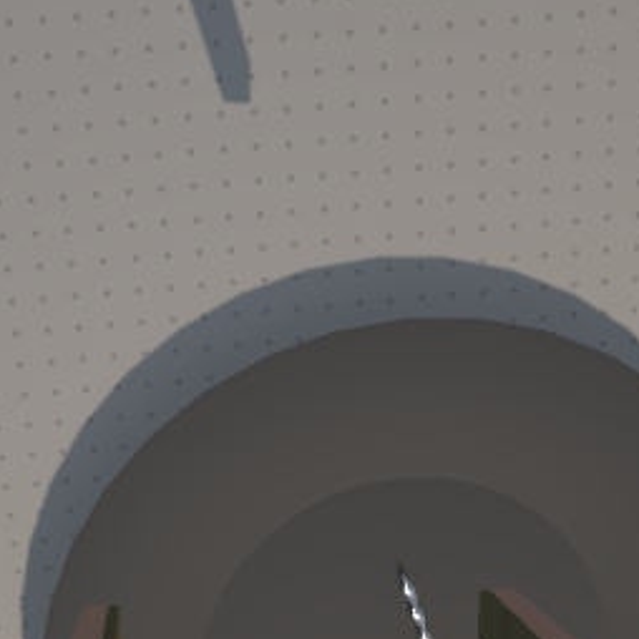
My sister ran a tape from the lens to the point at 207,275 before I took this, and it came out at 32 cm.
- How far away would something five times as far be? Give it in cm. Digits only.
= 160
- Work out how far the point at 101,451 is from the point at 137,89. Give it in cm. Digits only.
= 16.2
